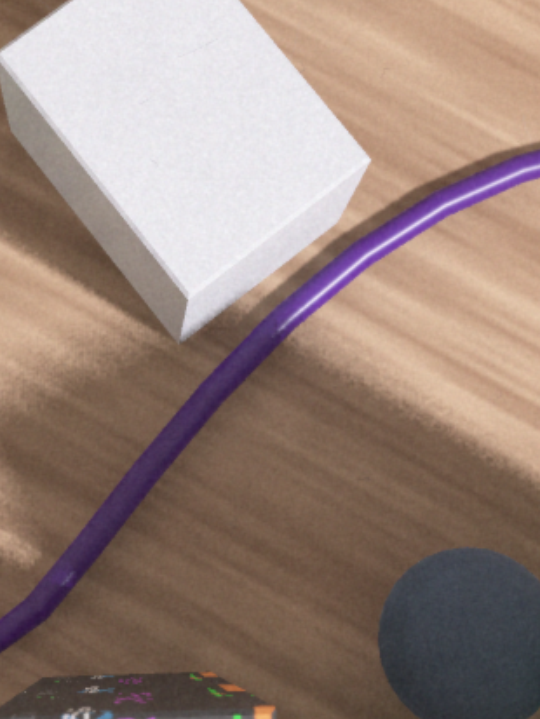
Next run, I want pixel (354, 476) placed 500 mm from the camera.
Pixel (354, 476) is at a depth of 416 mm.
